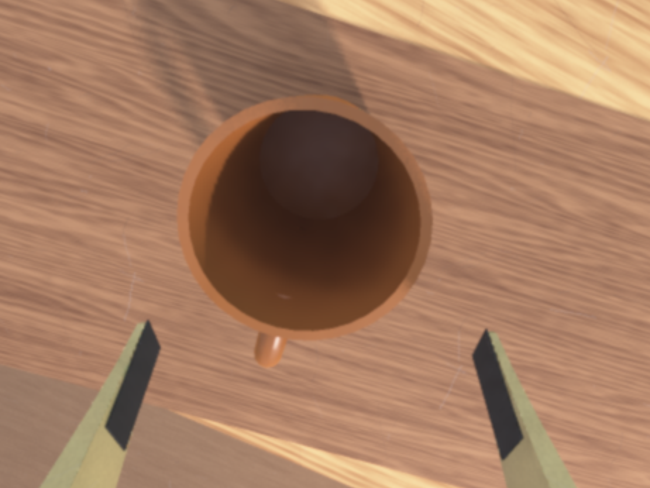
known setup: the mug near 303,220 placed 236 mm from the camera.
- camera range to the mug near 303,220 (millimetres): 236
